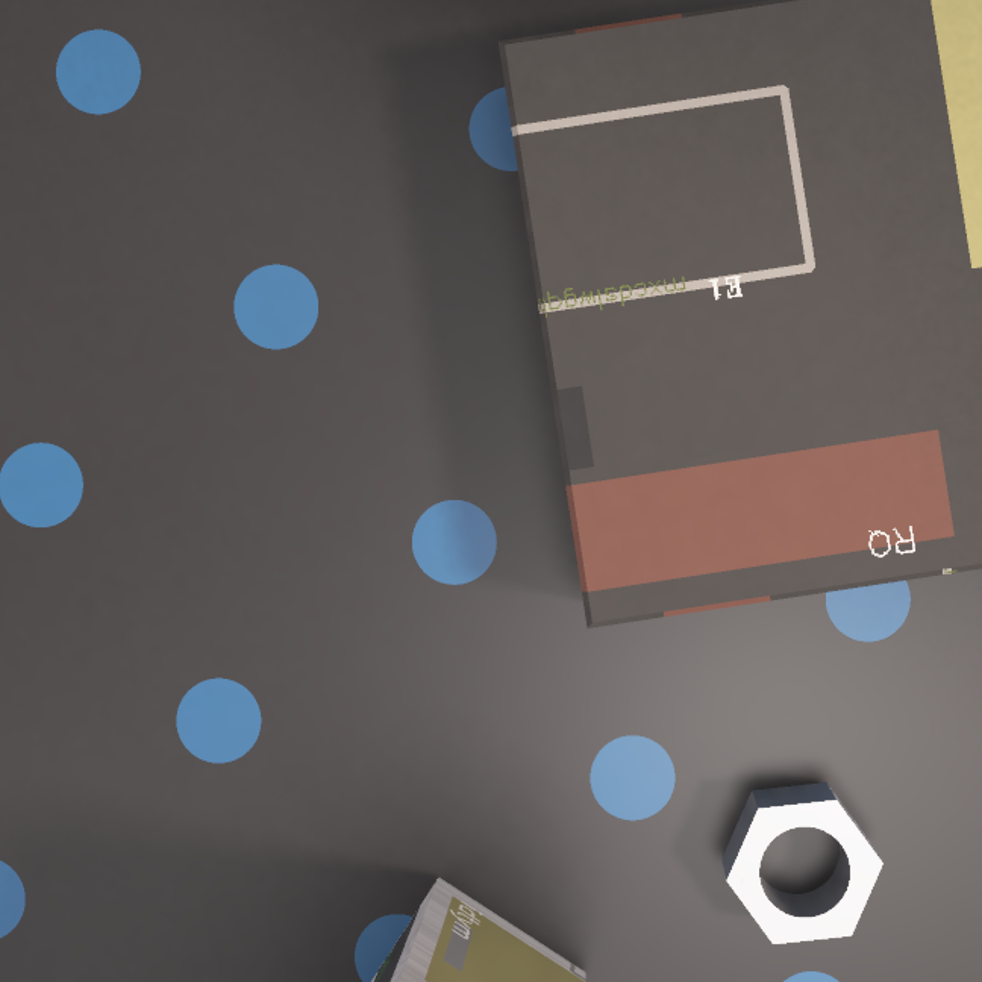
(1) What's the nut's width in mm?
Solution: 20mm.
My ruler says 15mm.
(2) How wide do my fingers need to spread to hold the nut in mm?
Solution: 15mm.
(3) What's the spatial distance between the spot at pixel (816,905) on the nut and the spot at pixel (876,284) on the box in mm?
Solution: 69mm.
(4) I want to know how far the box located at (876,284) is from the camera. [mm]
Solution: 147mm.
